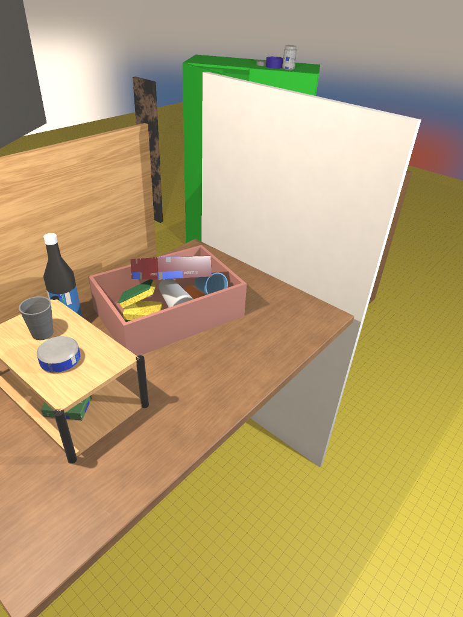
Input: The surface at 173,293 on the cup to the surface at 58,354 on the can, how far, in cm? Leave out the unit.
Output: 42.3
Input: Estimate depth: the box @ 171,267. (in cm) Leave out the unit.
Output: 121
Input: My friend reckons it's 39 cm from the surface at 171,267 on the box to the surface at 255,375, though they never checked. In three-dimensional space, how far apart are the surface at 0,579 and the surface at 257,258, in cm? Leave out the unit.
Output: 119.7
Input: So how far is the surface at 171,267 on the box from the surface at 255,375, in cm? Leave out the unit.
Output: 36.3
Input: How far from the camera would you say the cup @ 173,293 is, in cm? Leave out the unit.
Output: 129.6
